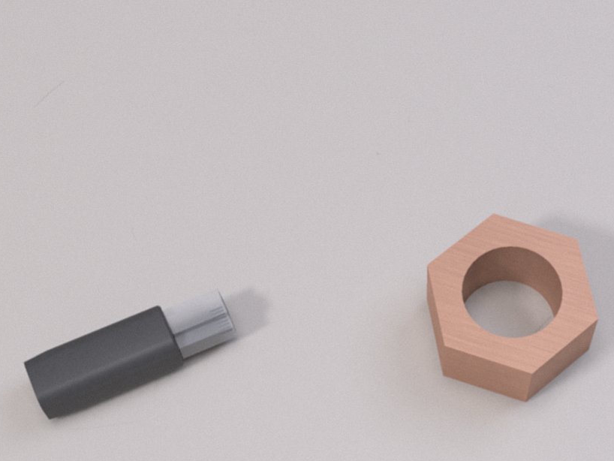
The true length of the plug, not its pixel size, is 51 mm.
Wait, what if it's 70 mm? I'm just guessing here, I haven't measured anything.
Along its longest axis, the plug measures 51 mm.
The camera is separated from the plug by 340 mm.
